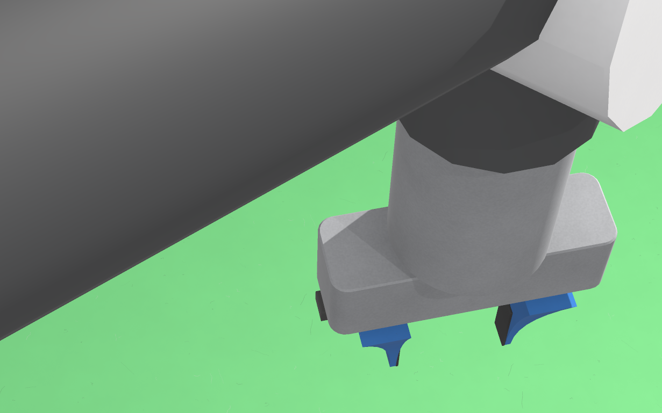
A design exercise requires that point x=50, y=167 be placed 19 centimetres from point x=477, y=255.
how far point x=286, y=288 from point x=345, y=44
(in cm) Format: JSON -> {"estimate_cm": 167.3}
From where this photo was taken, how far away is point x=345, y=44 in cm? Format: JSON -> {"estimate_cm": 24.5}
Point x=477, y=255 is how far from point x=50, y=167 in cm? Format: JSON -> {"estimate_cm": 24.9}
